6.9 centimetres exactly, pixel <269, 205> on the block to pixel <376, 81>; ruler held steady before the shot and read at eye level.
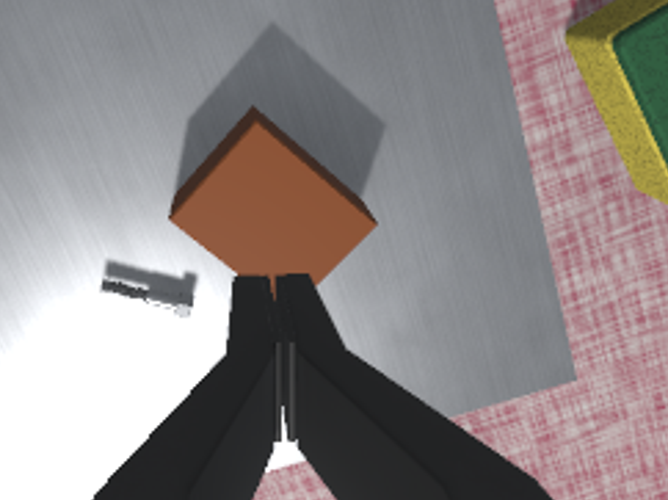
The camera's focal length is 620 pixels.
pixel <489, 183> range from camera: 28 centimetres
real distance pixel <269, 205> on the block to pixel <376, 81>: 6.9 centimetres
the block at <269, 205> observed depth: 23.4 centimetres
